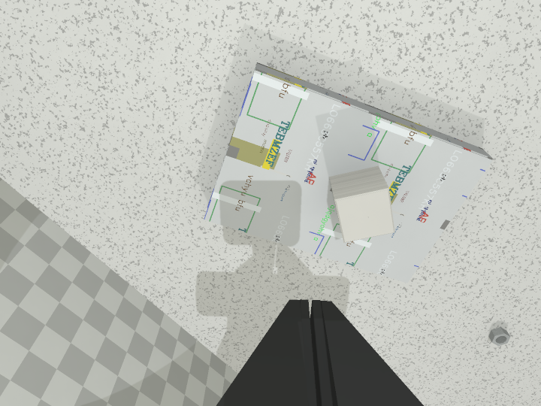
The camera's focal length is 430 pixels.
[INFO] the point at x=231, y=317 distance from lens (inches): 17.1
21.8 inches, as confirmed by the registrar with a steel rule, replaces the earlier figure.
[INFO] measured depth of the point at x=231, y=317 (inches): 21.8
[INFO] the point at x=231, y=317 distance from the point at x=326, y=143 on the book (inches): 10.8
